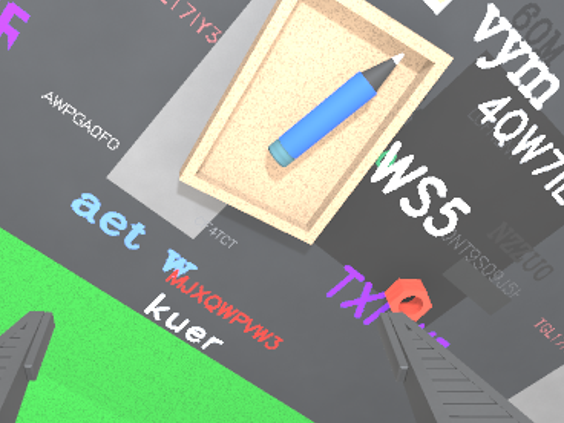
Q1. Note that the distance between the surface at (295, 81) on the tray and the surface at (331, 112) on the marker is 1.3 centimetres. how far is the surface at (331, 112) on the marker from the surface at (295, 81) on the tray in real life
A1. The 3D distance between the surface at (295, 81) on the tray and the surface at (331, 112) on the marker comes to 1.3 centimetres.

